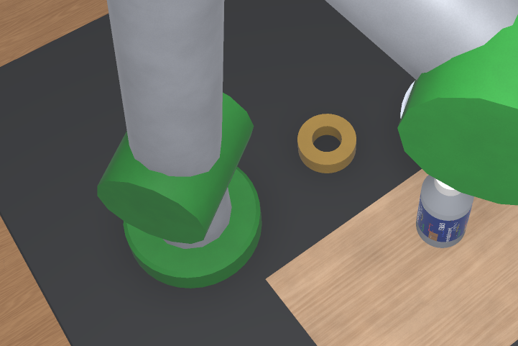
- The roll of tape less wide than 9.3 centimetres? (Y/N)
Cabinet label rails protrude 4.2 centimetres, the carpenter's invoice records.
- Y
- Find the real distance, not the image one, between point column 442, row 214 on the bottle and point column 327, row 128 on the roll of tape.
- 18.4 centimetres
